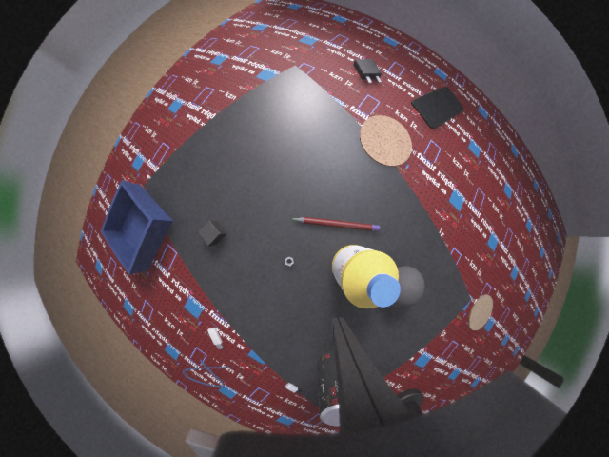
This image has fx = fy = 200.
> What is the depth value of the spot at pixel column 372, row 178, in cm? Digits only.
31
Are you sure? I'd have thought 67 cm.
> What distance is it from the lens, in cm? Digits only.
31
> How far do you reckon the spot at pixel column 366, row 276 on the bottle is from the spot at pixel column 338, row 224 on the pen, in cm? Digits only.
13
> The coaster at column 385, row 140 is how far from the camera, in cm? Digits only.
31
